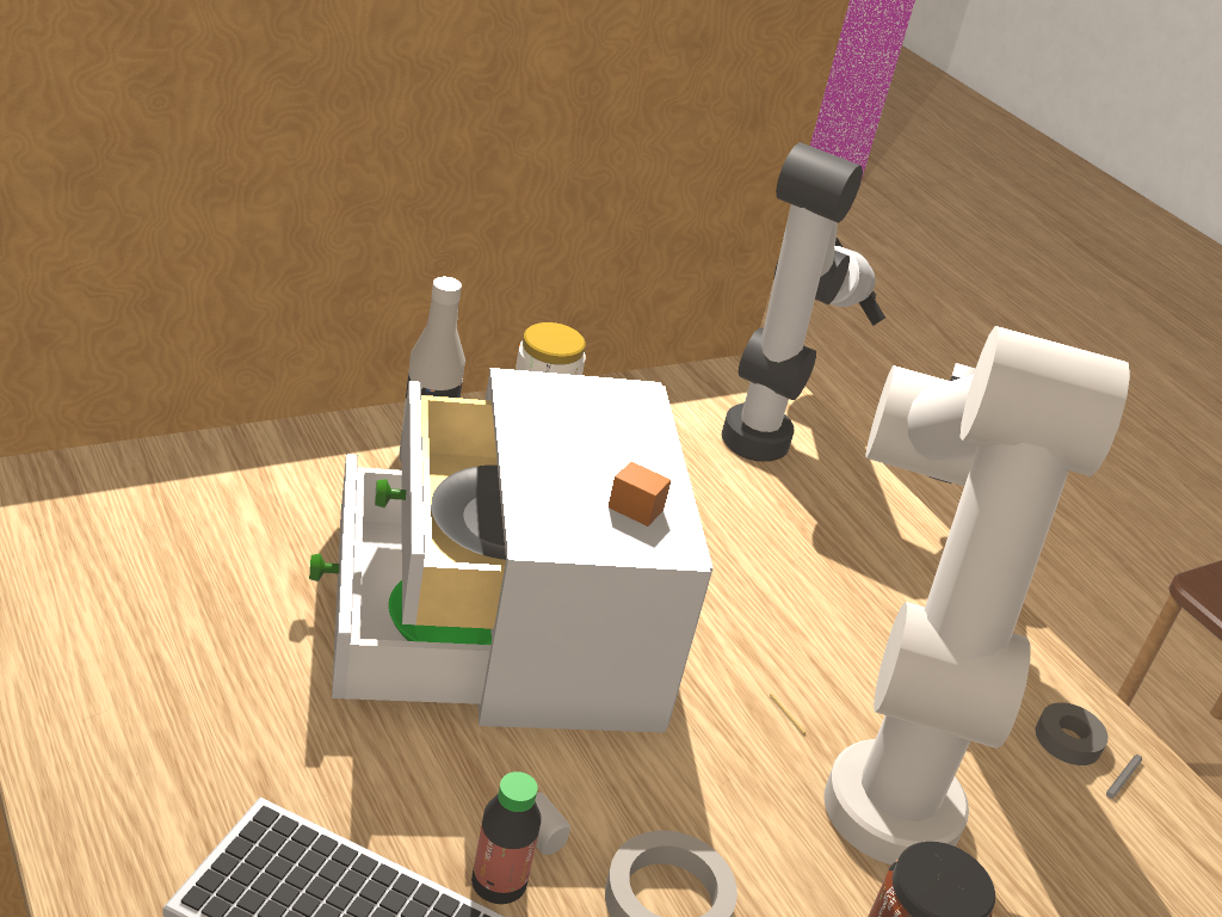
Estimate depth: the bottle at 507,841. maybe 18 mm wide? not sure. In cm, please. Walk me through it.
True size ≈ 4.6 cm
Endpoints: (479, 832), (536, 843)
Size in the image = √((536 − 479)² + (843 − 832)²) = 58 px
Focal length ≈ 1460 px
Distance from the camera = focal length × true size / size in the image = 1460 × 4.6 / 58 = 115.8 cm
